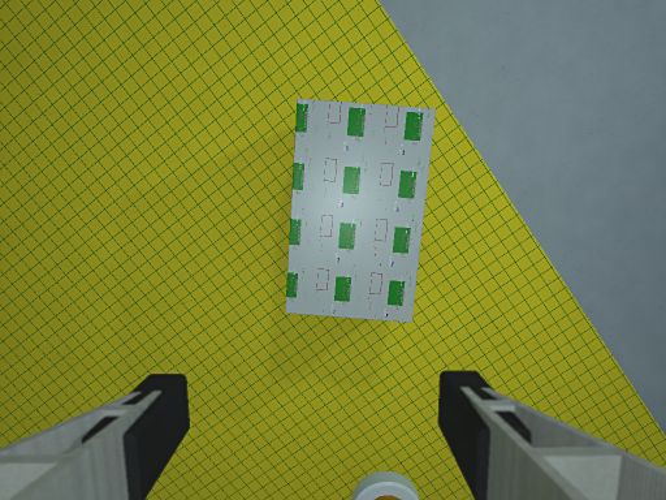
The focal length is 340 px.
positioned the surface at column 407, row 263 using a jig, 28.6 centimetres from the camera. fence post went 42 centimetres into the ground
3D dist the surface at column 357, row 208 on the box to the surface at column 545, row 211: 85.4 centimetres
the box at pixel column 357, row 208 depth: 28 centimetres
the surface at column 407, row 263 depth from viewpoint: 28.6 centimetres
